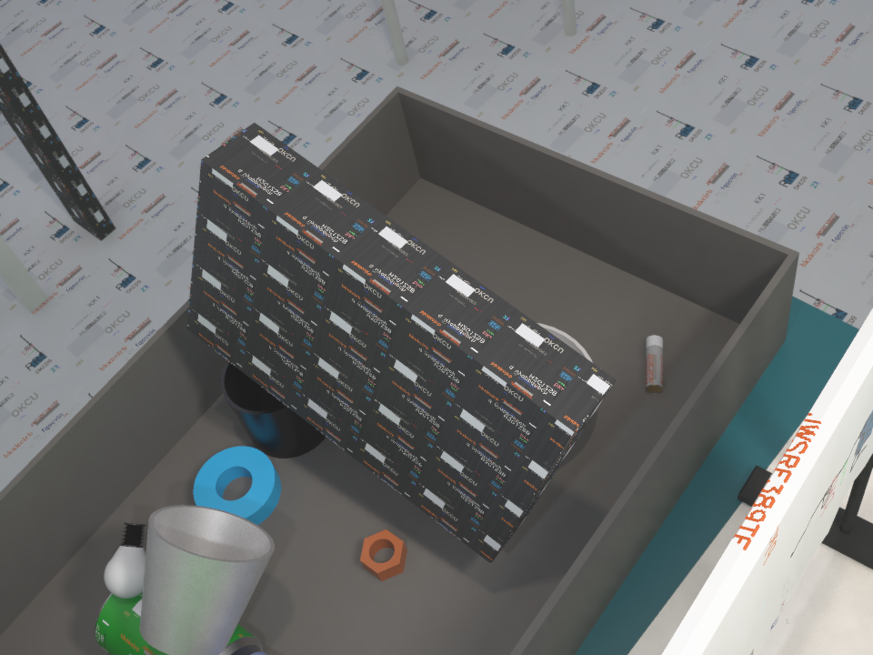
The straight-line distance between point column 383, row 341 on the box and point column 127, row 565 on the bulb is 10.4 inches.
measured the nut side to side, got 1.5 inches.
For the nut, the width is 1.5 inches.
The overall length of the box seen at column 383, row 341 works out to 12.3 inches.
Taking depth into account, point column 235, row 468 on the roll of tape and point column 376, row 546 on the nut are 6 inches apart.
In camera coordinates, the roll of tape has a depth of 38.6 inches.
